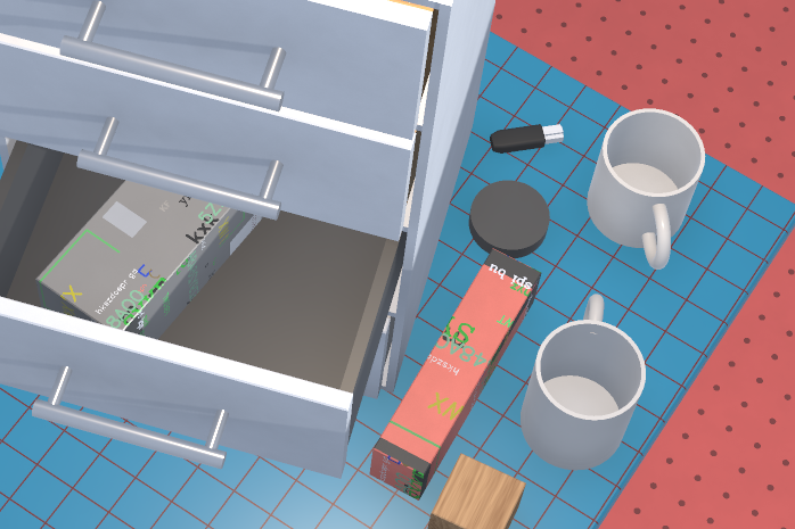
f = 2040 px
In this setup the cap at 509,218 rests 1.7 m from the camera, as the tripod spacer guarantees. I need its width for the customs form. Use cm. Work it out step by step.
Depth ≈ 170.0 cm (given)
Edge pixels: (471, 210), (548, 226)
Apparent size = √((548 - 471)² + (226 - 210)²) = 79 px
Real size = depth × apparent size / focal length = 170.0 × 79 / 2040 = 6.6 cm
